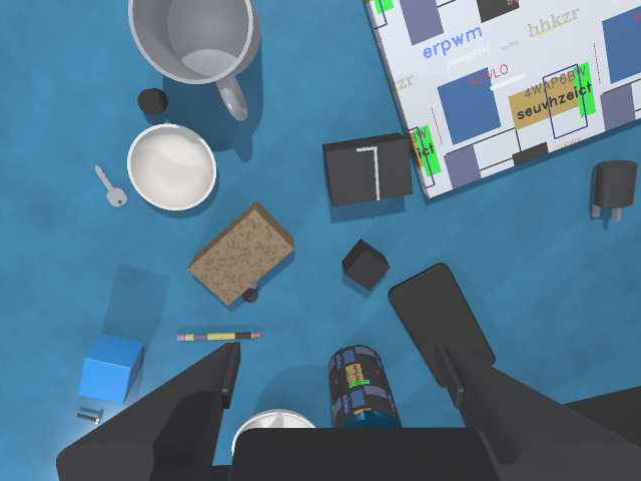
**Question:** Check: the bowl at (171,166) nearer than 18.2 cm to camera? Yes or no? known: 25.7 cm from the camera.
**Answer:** No

